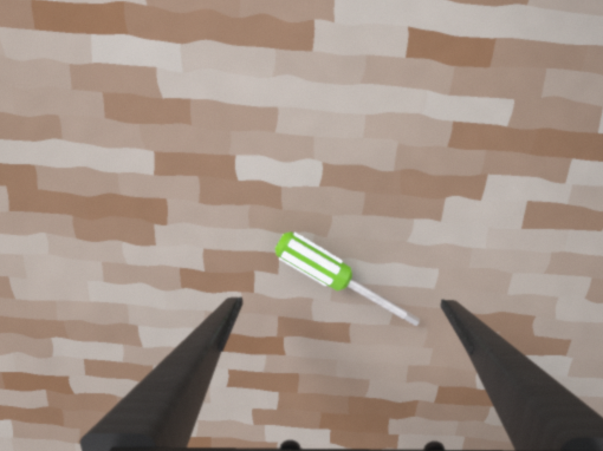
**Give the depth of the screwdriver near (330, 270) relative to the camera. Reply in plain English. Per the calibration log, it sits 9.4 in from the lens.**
The scene depth at the screwdriver near (330, 270) is 9.4 in.

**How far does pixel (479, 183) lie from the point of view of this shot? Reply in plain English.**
The scene depth at pixel (479, 183) is 9.2 in.

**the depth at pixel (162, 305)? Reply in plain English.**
Pixel (162, 305) sits 10.9 in from the camera.

